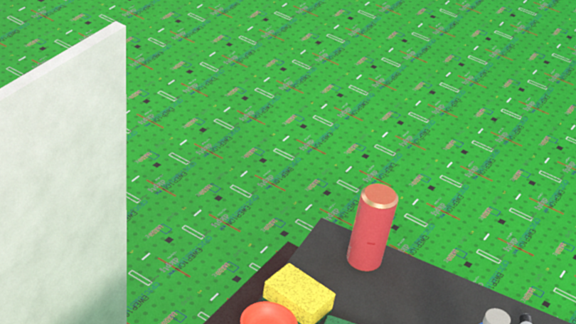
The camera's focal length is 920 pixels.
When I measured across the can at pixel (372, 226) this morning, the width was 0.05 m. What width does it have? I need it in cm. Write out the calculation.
True size ≈ 5.0 cm (your figure)
So the width is 5.0 cm.
